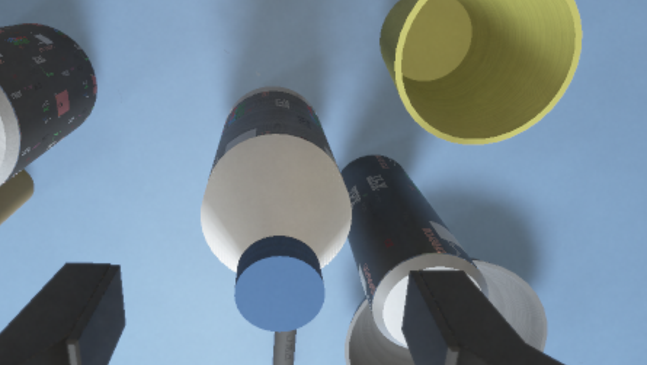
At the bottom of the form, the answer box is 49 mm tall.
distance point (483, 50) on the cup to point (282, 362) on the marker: 272 mm
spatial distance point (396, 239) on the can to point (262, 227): 83 mm
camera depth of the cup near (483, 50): 290 mm
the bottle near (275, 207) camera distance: 172 mm
